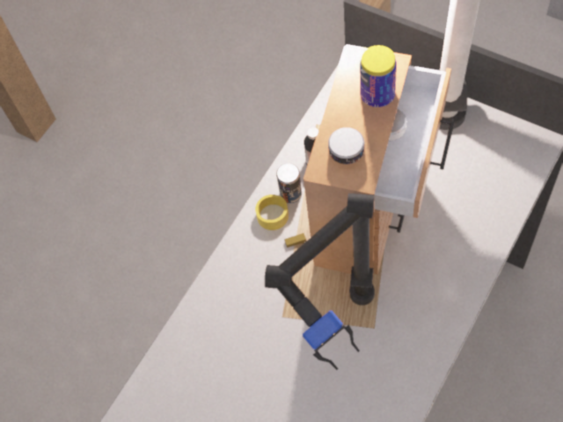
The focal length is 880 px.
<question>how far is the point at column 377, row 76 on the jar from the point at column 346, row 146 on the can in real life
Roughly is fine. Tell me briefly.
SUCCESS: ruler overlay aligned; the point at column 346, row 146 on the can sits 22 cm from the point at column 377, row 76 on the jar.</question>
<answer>Straight line: 22 cm.</answer>
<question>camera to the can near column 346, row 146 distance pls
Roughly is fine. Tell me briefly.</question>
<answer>The depth is 258 cm.</answer>
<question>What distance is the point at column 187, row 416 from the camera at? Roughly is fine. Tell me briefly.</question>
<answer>That's 288 cm.</answer>
